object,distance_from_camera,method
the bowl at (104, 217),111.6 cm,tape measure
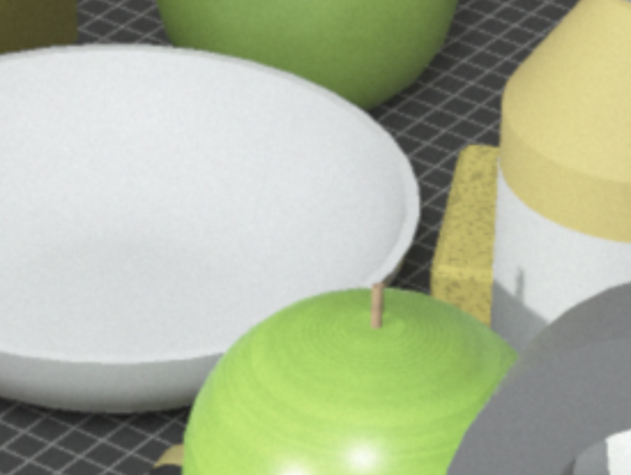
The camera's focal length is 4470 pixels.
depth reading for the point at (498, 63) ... 119.7 cm
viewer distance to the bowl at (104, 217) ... 111.6 cm
